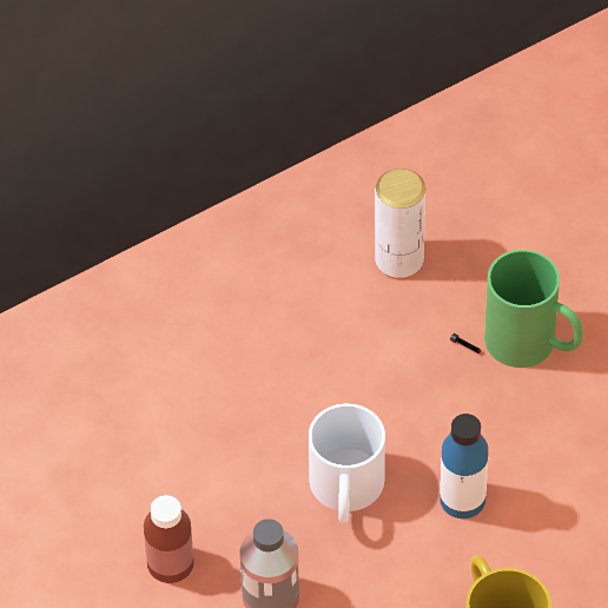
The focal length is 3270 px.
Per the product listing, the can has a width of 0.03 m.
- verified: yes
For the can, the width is 0.03 m.
